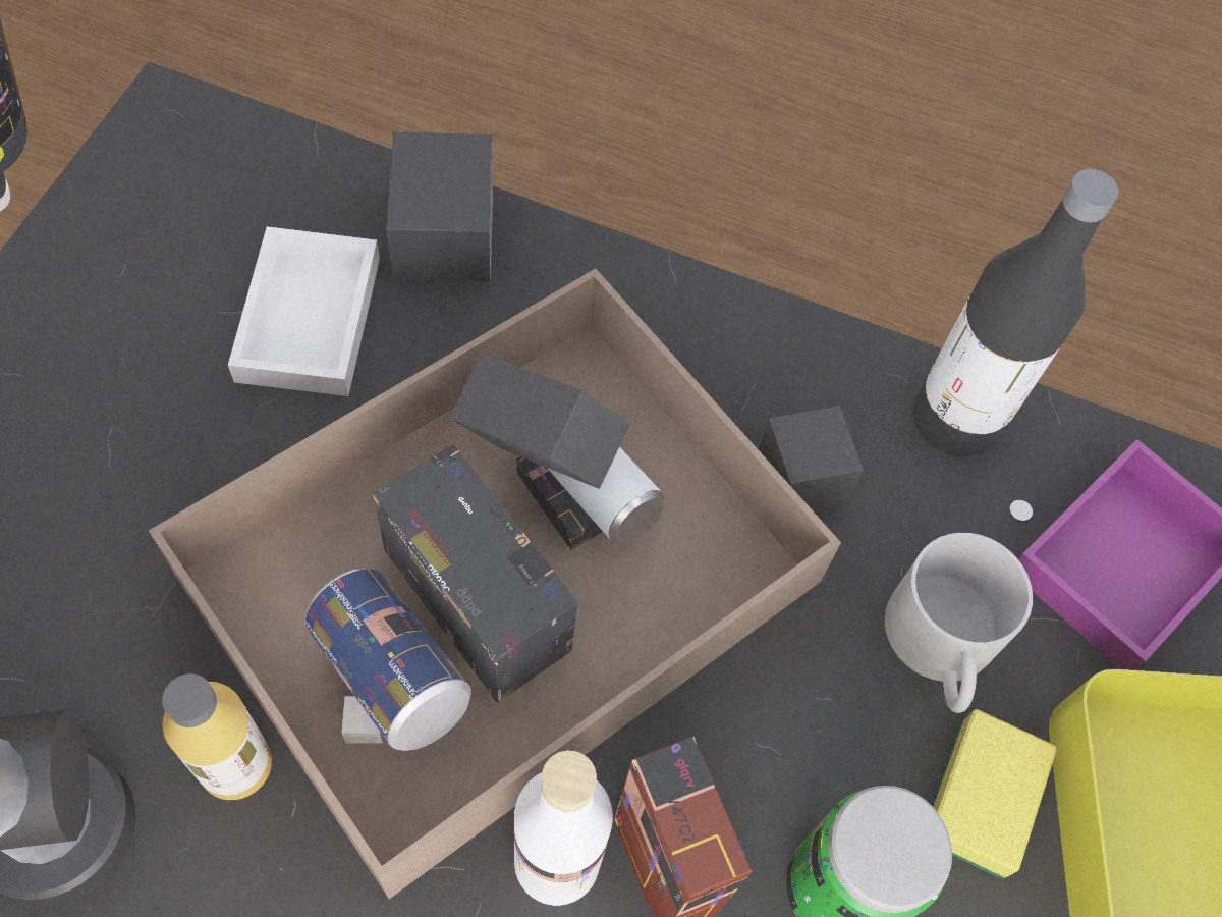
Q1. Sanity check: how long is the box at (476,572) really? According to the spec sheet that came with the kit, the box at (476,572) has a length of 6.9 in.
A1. 6.9 in, as you mentioned.

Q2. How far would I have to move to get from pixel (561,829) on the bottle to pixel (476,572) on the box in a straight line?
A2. It comes to 8.4 in.

